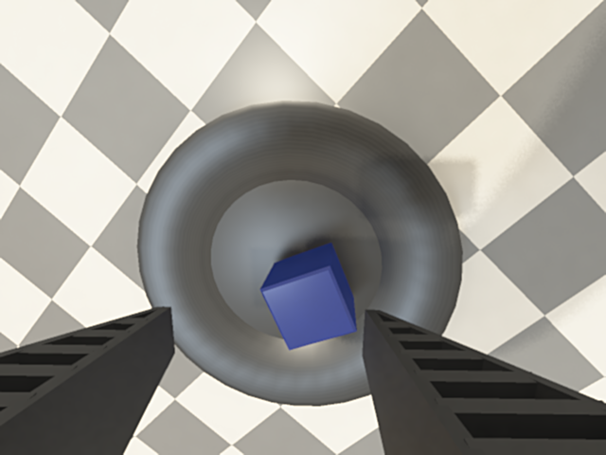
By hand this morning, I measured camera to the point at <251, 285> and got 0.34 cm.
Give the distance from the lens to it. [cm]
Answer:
Roughly 18.8 cm. The 0.34 cm figure must have the wrong number or unit.
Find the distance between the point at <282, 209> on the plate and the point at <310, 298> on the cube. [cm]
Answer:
around 5.4 cm
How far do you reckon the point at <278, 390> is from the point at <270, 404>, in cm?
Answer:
around 3.3 cm
